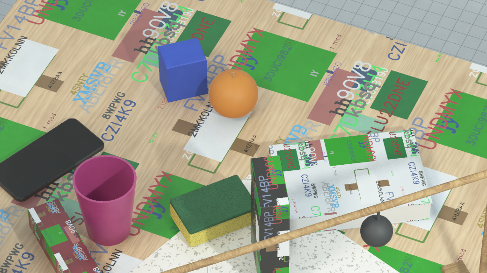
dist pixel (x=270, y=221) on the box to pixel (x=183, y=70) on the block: 0.38 m
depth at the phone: 3.04 m
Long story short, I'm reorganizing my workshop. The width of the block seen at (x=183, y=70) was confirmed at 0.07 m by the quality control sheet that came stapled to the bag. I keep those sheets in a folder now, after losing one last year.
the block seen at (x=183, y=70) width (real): 0.07 m
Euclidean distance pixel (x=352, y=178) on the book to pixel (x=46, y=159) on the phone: 0.41 m
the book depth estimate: 2.86 m
